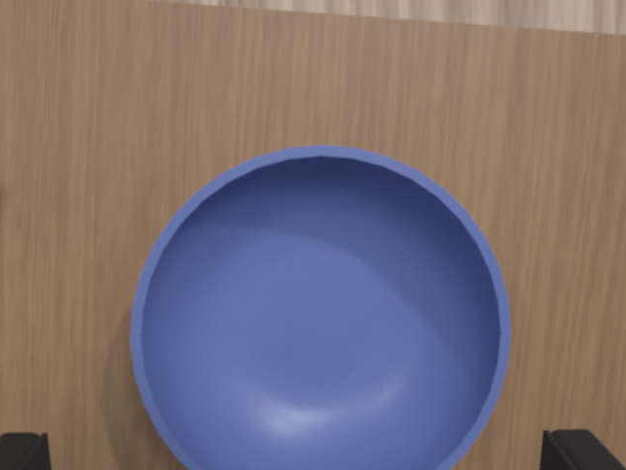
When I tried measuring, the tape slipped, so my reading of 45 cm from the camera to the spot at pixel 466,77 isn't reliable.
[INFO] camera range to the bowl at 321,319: 20.3 cm
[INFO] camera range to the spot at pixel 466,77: 20.5 cm
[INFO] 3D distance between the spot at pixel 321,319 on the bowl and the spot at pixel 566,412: 9.2 cm
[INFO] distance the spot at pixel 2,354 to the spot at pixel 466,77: 17.9 cm
